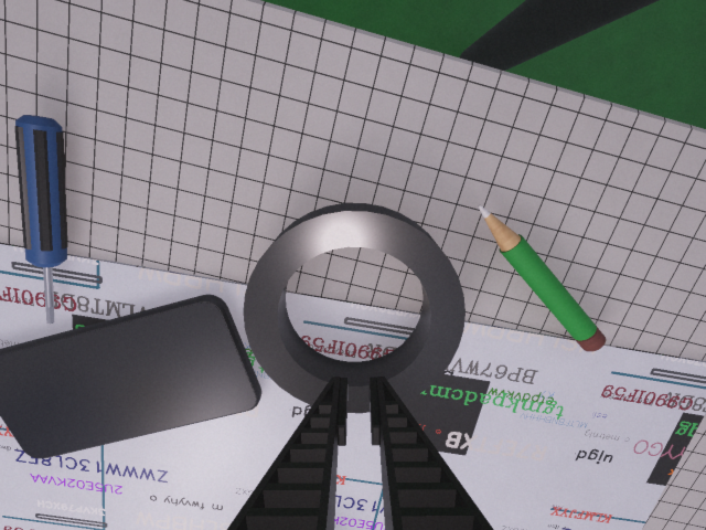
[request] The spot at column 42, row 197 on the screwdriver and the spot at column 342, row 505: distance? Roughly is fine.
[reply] 10 inches
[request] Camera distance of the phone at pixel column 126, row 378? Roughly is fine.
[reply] 9 inches
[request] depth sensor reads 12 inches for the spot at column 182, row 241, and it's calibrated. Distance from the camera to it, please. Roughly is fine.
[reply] 12 inches
